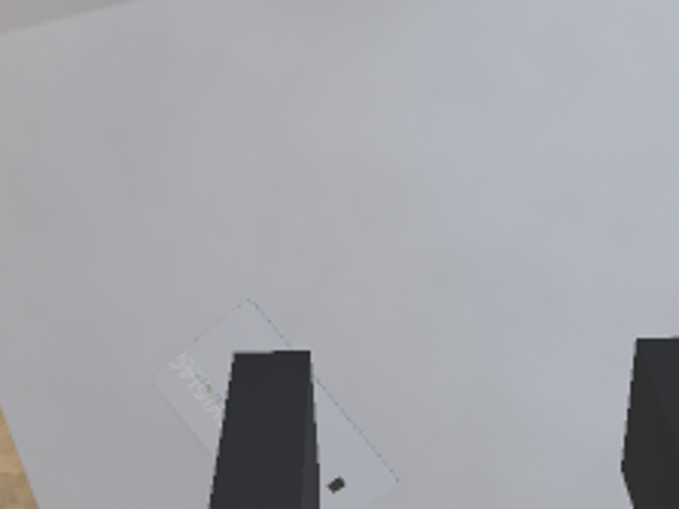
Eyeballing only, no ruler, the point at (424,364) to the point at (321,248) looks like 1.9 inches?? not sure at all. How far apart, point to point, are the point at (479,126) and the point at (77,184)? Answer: about 6 inches
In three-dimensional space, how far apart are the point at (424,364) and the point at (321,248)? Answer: about 2.1 inches
